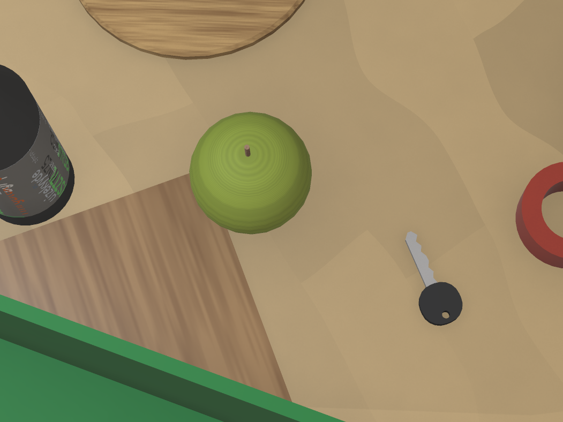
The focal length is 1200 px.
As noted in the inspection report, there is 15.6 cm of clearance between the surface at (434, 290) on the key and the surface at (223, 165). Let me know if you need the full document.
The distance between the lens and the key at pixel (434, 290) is 74.9 cm.
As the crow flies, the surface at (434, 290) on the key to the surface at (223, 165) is 15.6 cm.
